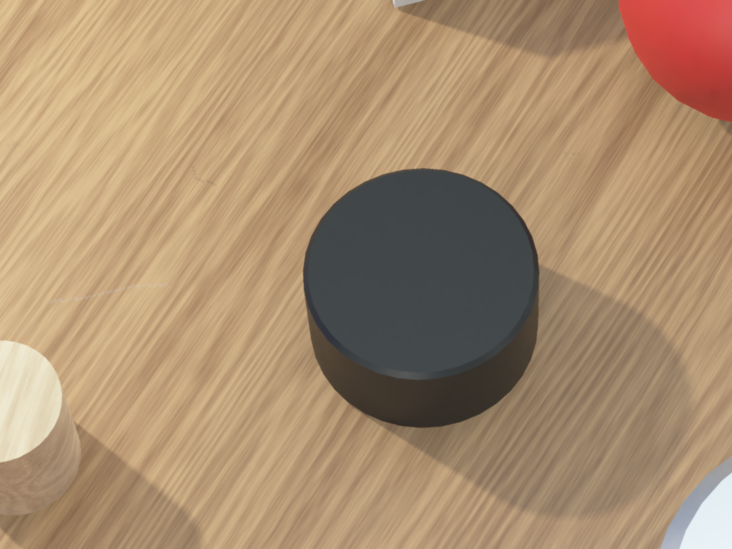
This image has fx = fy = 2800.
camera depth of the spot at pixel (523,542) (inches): 24
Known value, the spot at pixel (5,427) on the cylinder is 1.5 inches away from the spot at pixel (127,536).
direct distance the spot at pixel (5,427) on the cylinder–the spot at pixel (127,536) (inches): 1.5
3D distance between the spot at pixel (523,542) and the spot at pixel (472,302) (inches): 2
